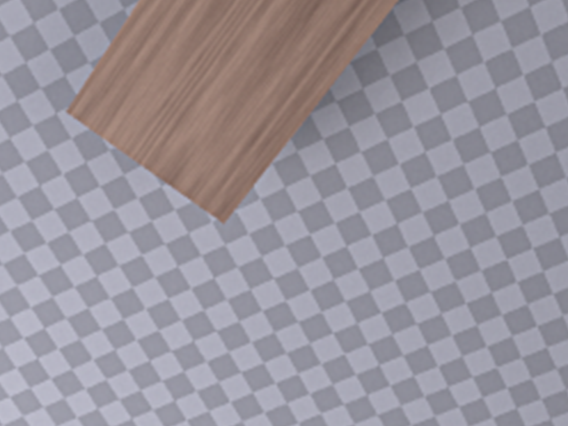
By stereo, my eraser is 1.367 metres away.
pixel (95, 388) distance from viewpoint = 0.349 metres.
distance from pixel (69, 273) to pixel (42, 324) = 0.026 metres.
